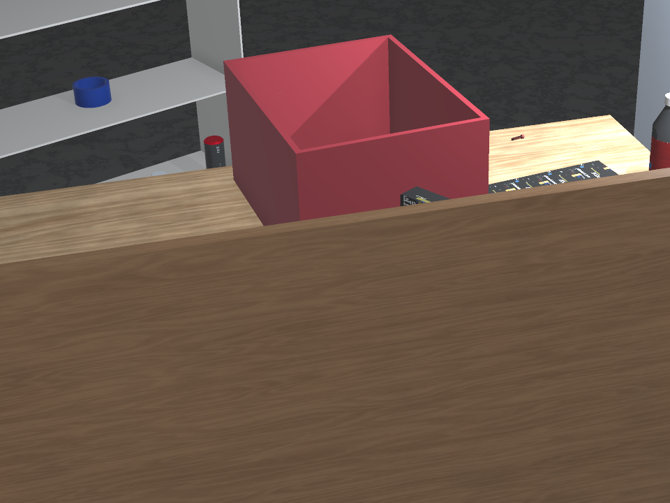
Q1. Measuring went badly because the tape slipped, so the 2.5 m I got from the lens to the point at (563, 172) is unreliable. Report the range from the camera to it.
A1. 2.19 m.

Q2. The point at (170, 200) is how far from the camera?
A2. 2.2 m.

